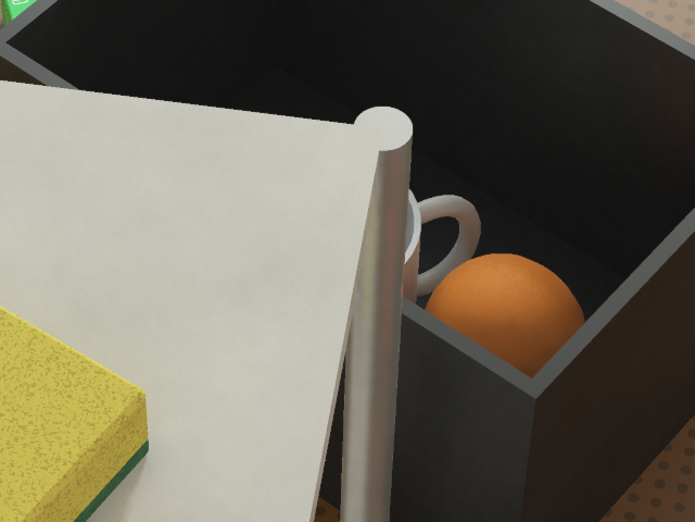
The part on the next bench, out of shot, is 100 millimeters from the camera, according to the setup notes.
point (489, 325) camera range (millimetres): 1178
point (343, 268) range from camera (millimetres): 910
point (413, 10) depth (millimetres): 1286
